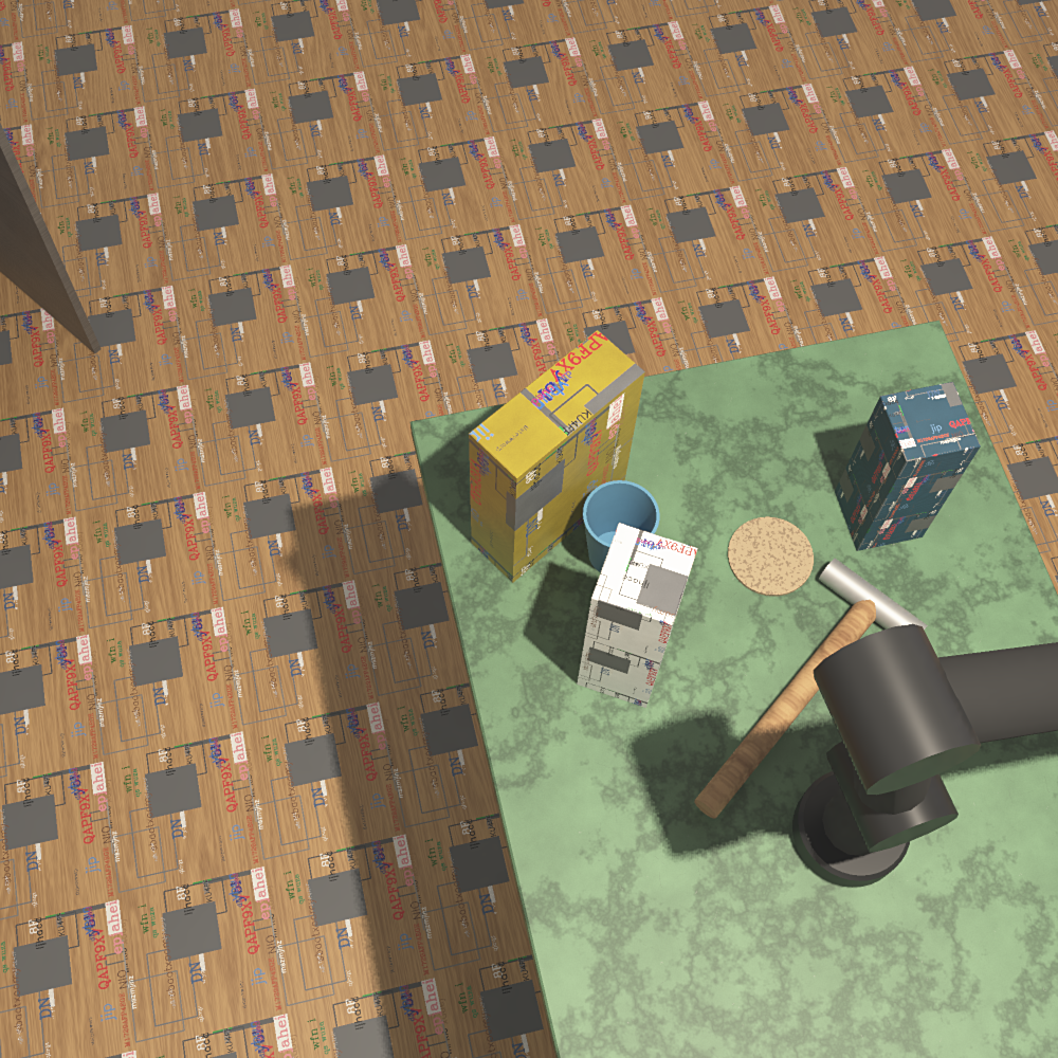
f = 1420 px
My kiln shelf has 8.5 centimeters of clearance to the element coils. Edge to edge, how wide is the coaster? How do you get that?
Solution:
Depth ~ 142.4 cm
Edge pixels: (728, 557), (813, 557)
Size in pixels = 813 - 728 = 85 px
Actual size = depth * size in pixels / focal length = 142.4 * 85 / 1420 = 8.5 cm
